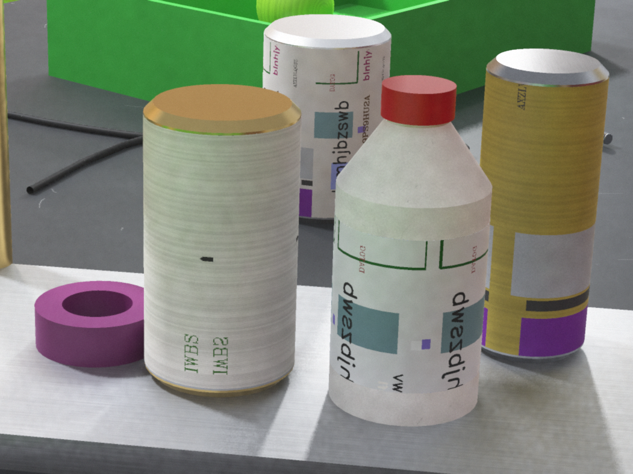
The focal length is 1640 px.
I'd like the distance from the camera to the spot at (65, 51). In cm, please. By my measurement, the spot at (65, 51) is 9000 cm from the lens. Roughly 124.8 cm. The 9000 cm figure must have the wrong number or unit.
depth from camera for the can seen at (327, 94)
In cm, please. 92.9 cm
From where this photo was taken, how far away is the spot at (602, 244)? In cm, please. 94.1 cm
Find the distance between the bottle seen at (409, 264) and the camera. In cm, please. 65.2 cm
